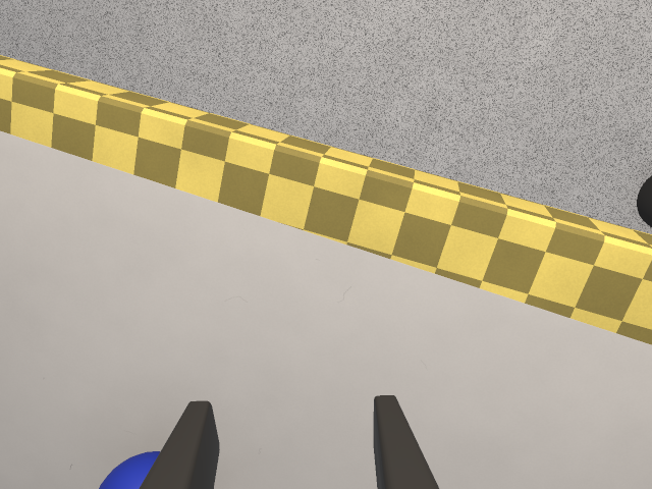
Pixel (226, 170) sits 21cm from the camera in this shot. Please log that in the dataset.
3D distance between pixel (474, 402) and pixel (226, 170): 13.1cm
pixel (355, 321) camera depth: 22.1cm
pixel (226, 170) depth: 21cm
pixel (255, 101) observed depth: 75.7cm
